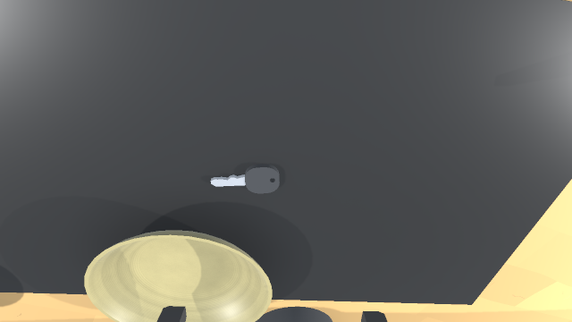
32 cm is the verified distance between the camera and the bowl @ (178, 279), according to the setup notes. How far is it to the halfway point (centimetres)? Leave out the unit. 16
